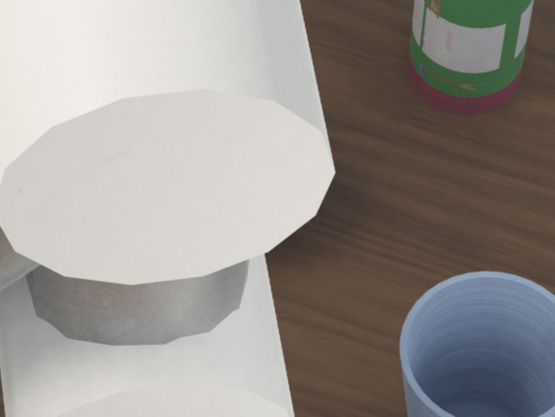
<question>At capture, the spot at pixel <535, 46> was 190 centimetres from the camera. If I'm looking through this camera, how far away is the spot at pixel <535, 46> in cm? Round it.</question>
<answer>190 centimetres</answer>
